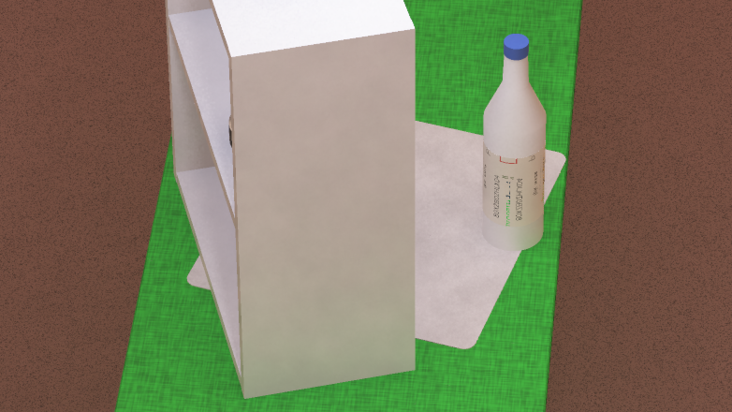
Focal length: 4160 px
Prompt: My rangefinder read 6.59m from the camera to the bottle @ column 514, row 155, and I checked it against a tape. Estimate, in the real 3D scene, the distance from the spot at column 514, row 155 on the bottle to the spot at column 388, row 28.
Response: 0.59m

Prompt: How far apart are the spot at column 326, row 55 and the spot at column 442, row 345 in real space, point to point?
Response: 0.69m

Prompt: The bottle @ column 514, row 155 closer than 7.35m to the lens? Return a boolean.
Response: True

